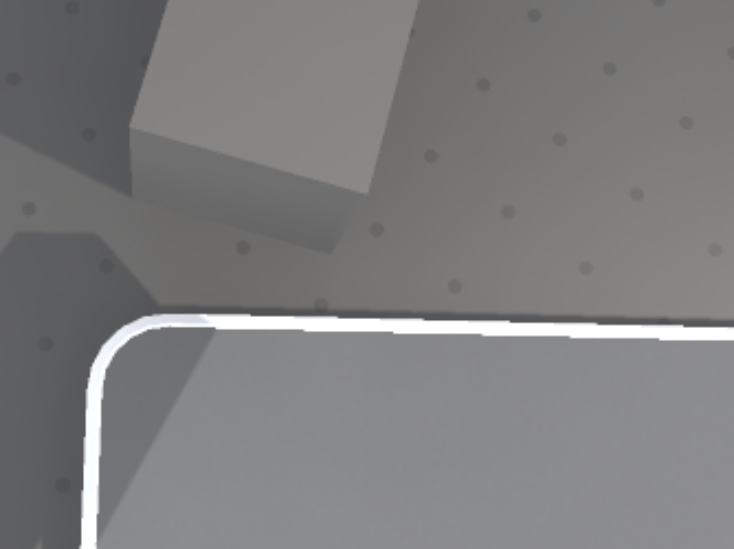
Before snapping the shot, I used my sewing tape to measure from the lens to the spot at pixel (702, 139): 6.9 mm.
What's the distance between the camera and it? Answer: That 6.9 mm doesn't fit this picture. I'd estimate 213 mm.
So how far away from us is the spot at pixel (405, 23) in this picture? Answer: about 172 mm
